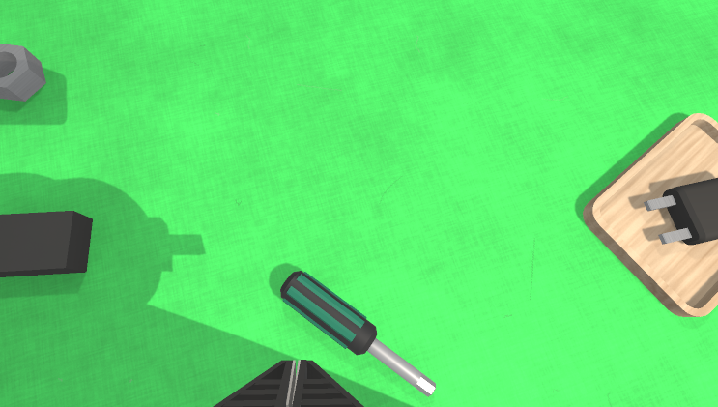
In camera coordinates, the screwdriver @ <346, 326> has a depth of 22 centimetres.
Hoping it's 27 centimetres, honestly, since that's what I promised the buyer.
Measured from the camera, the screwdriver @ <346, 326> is 22 centimetres away.
